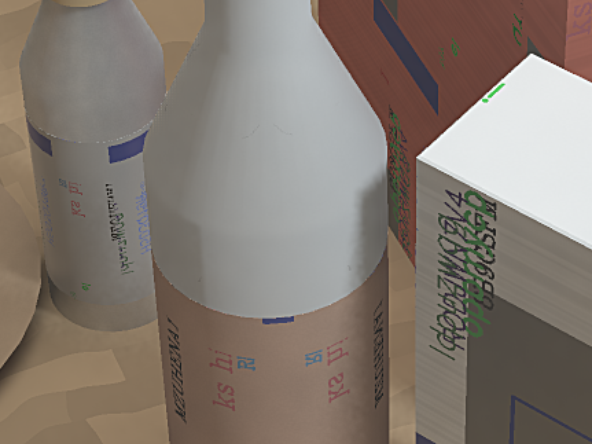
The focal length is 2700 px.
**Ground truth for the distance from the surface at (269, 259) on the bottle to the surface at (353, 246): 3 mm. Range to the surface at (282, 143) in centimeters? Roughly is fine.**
80cm

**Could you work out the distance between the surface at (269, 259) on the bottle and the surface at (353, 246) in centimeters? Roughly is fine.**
That 3 mm doesn't fit this picture. I'd estimate 3cm.

